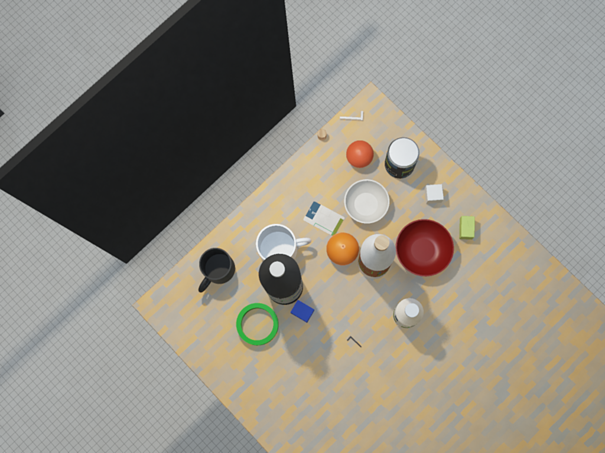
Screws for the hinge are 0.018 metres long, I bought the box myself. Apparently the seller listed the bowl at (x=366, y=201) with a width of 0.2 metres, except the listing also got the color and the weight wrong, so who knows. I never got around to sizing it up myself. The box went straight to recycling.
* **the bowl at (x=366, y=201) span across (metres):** 0.1
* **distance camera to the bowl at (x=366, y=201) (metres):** 2
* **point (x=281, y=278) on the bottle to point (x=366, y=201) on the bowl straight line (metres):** 0.4
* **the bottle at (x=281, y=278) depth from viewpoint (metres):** 1.7
